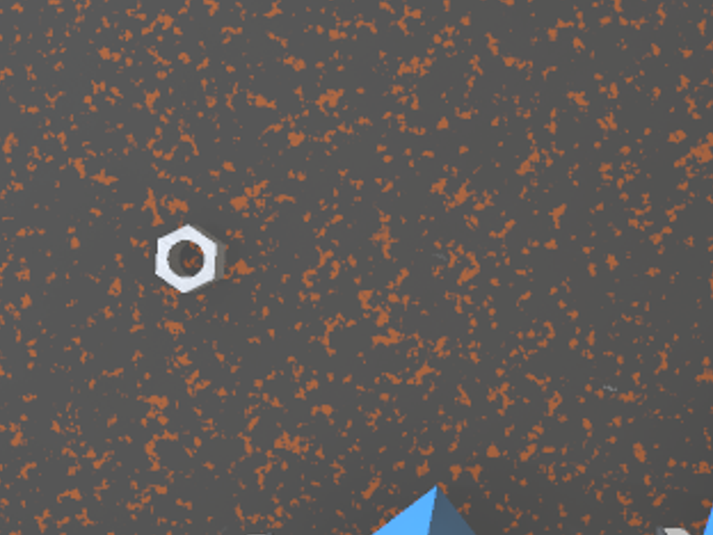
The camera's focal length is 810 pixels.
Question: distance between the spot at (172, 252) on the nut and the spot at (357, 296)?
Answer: Around 5.2 centimetres.

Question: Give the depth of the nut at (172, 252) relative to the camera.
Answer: Somewhere near 22.7 centimetres.

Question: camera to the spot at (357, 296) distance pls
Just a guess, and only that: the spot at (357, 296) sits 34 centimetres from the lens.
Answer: Looks like 22.5 centimetres.

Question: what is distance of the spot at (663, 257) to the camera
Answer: Looks like 21.2 centimetres.

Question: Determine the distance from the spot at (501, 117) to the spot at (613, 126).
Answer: About 3 centimetres, straight-line.

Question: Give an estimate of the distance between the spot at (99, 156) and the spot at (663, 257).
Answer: Roughly 15.9 centimetres.

